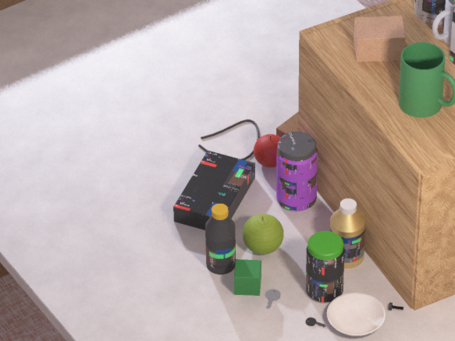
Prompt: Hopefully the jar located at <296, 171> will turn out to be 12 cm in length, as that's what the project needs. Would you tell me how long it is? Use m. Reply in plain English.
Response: It's about 0.16 m long.

